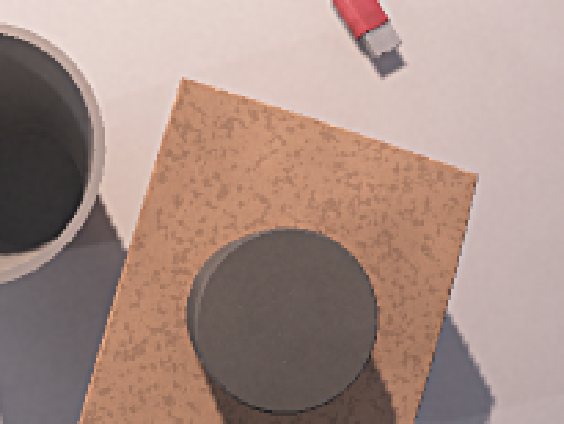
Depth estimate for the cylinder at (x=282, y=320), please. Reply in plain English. 0.166 metres, roughly.
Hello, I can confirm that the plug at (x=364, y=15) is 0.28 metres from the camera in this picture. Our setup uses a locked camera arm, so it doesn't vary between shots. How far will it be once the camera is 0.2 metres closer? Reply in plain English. That comes to 0.08 metres.
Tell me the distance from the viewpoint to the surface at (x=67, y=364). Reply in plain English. It's 0.254 metres away.
